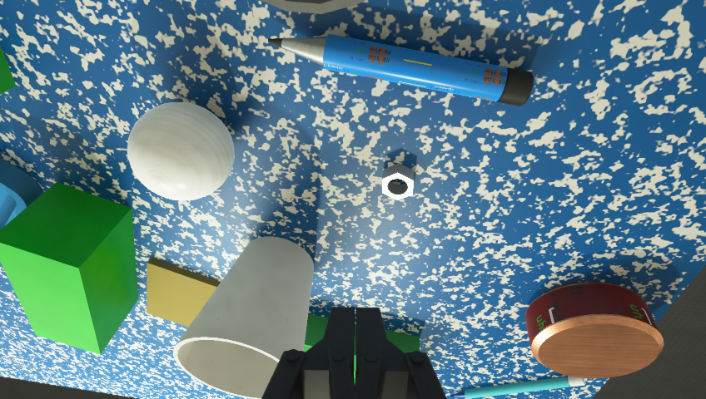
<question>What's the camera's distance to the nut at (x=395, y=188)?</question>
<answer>9.8 in</answer>
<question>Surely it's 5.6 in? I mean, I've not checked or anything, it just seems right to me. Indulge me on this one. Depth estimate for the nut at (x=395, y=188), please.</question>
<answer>9.8 in</answer>
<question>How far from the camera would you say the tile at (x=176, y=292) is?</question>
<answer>14.7 in</answer>
